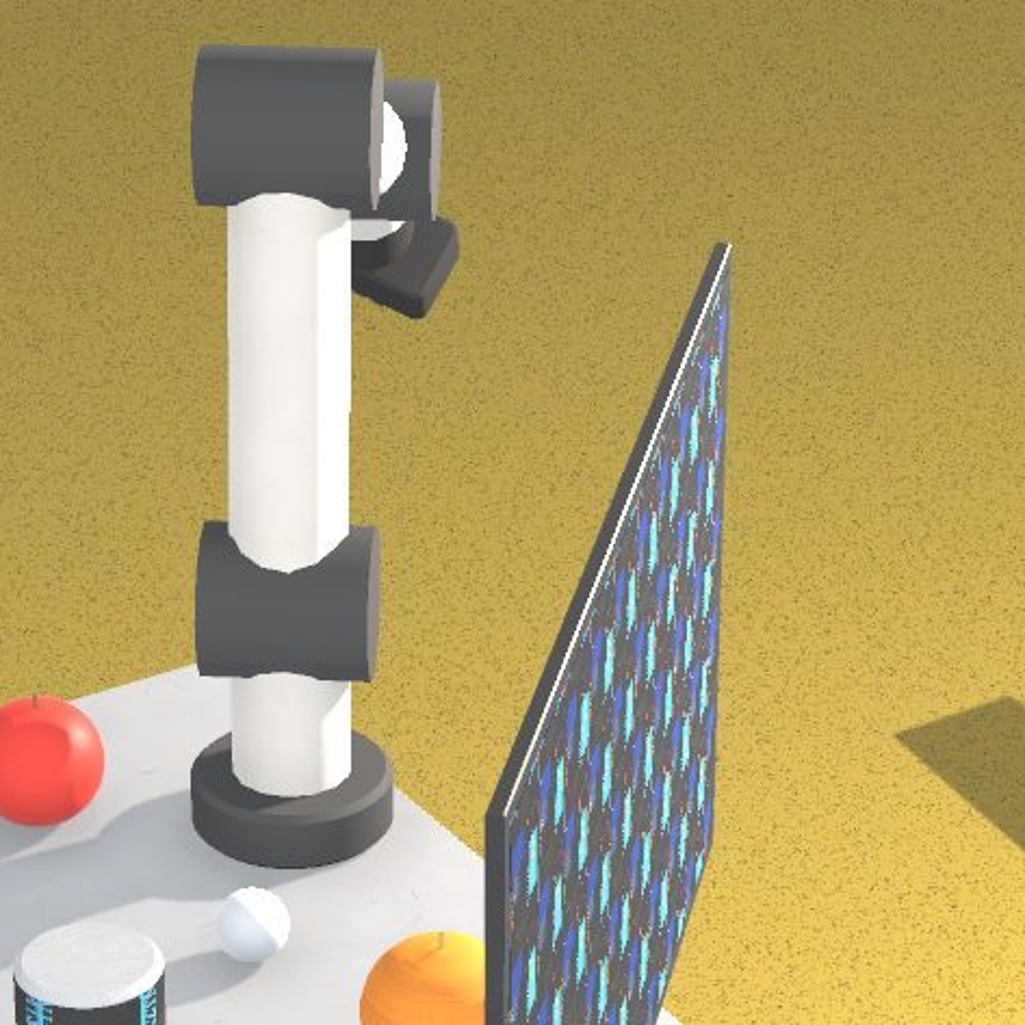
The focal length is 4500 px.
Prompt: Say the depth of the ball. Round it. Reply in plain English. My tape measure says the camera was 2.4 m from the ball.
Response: The ball has a depth from the camera of 2.4 m.

